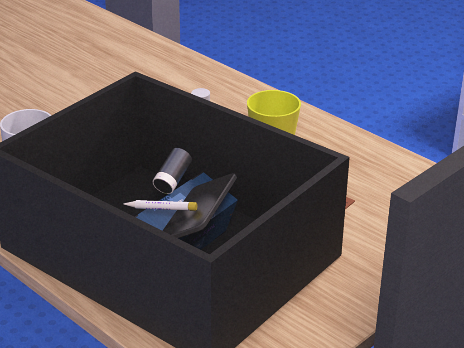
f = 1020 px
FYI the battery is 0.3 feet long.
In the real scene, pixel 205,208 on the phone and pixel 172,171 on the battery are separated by 0.5 feet, point to point.
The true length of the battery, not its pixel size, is 0.3 feet.
